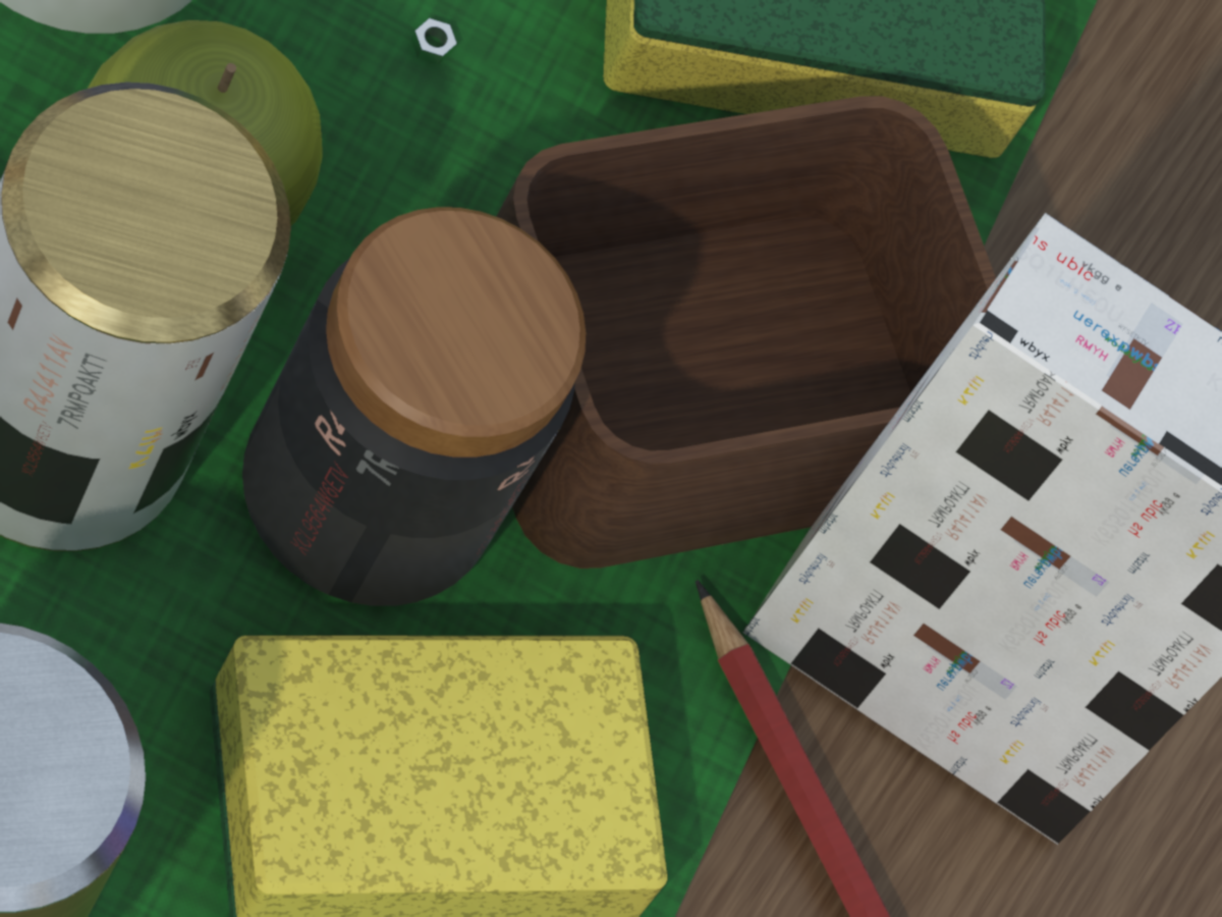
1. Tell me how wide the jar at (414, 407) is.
63mm
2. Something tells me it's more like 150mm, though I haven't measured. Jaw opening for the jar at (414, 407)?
63mm
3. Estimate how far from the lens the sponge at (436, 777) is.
1205mm
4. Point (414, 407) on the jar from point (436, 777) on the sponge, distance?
95mm
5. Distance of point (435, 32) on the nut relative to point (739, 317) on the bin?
109mm
